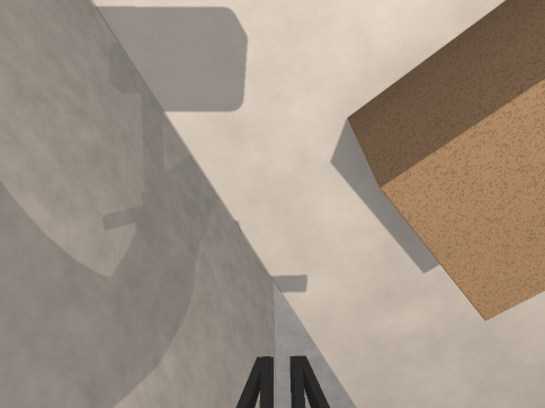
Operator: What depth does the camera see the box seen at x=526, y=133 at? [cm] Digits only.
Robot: 18.4
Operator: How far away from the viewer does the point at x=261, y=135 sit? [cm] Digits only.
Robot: 28.2
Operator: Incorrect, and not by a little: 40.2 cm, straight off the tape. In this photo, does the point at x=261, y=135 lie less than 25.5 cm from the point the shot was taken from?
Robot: No.
